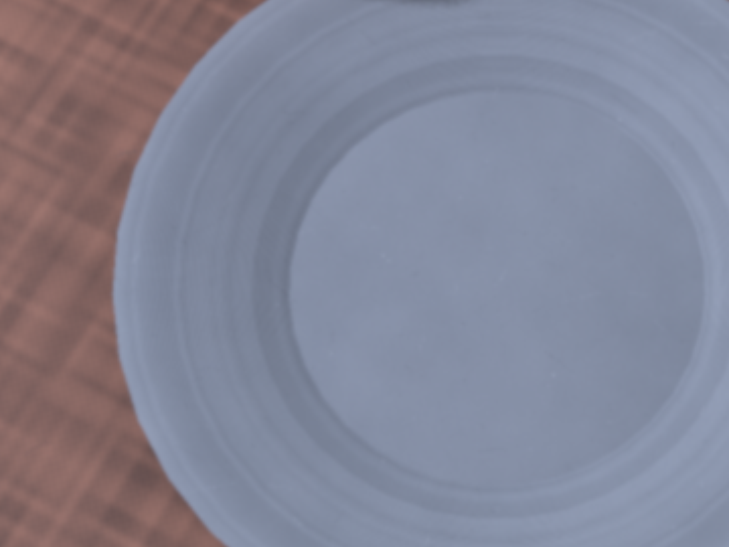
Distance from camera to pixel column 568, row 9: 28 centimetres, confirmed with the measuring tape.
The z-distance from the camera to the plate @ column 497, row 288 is 27 centimetres.
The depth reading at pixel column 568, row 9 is 28 centimetres.
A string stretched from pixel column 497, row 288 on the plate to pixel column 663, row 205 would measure 3.4 centimetres.
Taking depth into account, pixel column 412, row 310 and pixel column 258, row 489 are 4.2 centimetres apart.
